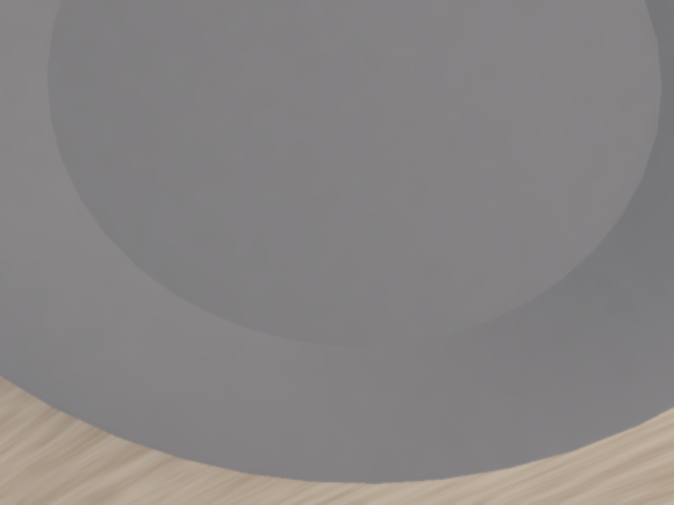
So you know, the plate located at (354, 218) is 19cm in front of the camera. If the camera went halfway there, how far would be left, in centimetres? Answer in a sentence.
That comes to 9.5cm.

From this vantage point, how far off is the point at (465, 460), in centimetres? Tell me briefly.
23.5cm.

